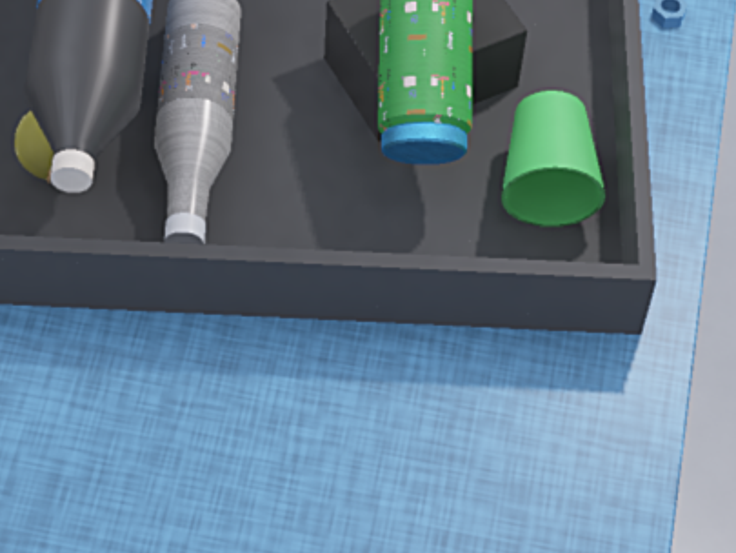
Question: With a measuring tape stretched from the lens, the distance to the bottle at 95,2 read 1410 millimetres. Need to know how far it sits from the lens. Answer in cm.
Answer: 141 cm

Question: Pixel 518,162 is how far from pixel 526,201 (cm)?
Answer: 5 cm

